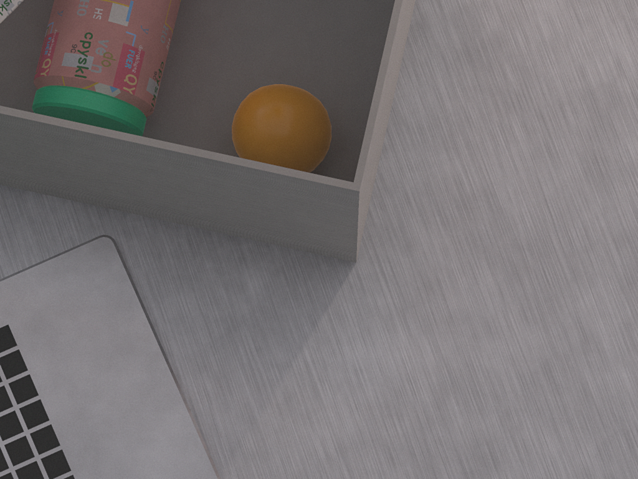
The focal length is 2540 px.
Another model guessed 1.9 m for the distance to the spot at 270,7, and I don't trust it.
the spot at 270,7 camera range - 1.8 m.
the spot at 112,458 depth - 1.7 m.
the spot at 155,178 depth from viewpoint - 1.7 m.
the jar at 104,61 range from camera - 1.7 m.
